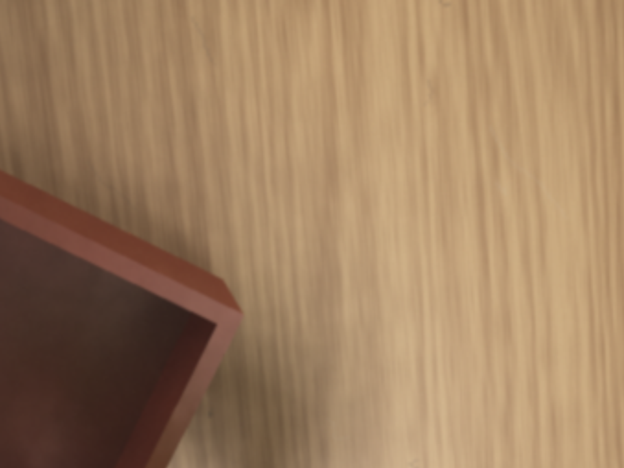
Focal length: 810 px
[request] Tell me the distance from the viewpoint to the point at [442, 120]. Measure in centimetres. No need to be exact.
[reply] Approximately 17cm.
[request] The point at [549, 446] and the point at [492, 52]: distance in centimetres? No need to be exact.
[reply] ~8cm
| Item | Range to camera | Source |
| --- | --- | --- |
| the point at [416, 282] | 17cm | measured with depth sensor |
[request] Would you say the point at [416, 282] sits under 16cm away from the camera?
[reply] No
